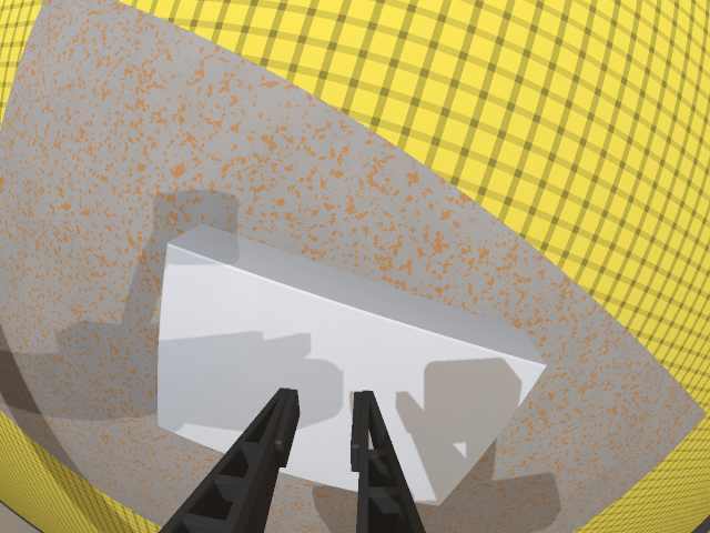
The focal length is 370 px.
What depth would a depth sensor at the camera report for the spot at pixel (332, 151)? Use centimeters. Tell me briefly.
About 14 cm.
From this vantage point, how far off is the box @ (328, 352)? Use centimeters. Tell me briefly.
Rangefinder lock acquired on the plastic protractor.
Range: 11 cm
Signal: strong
Approximately 14 cm.
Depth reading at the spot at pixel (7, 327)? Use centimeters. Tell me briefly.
19 cm.
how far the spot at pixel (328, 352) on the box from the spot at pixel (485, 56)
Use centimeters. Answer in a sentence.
I get 14 cm.
